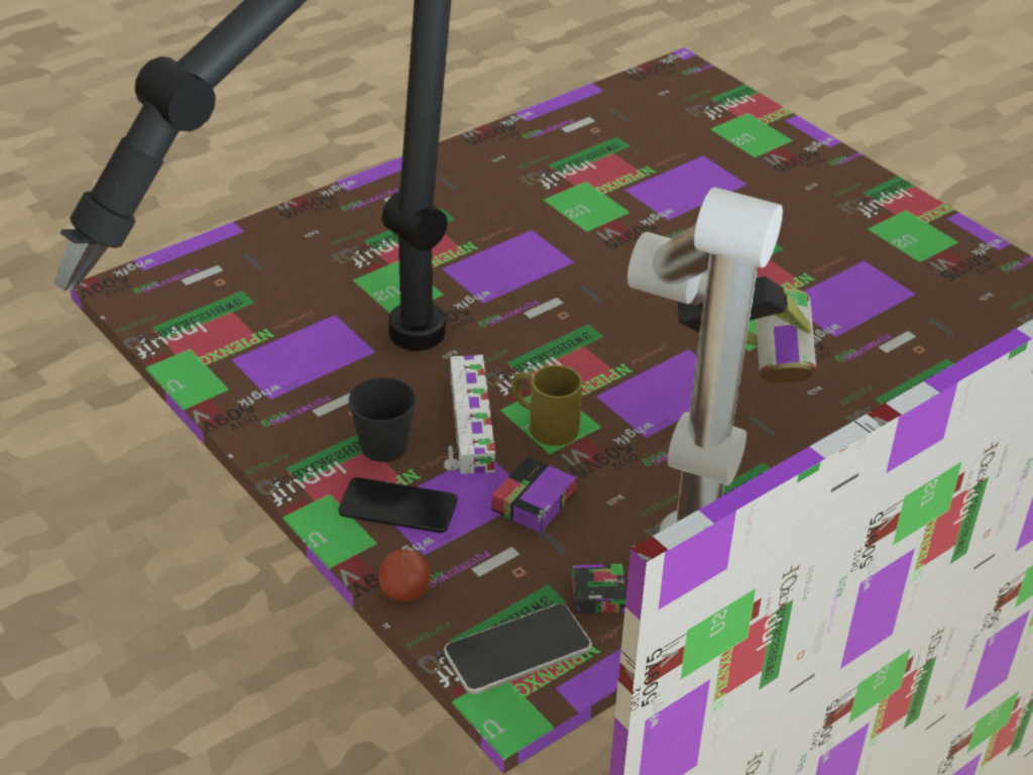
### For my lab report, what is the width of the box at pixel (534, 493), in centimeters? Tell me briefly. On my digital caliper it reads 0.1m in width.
10 centimeters

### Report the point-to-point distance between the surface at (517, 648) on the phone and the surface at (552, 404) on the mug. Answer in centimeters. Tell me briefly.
Straight line: 45 centimeters.

